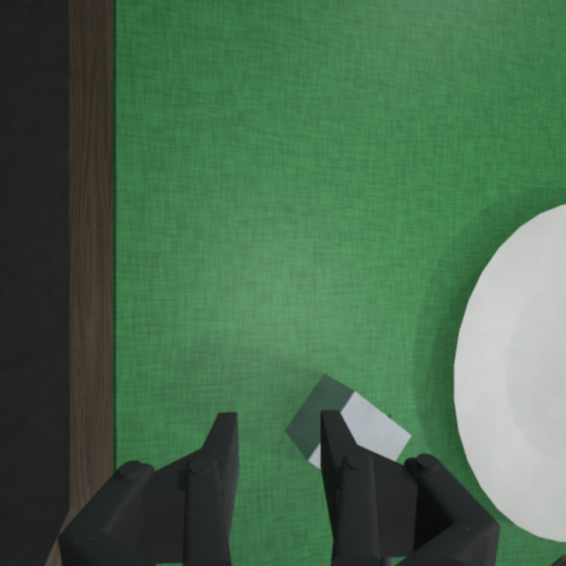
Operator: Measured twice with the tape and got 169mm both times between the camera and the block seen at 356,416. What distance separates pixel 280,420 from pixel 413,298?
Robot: around 101mm
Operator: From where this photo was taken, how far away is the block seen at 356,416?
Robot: 169mm
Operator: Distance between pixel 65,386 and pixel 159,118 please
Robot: around 649mm
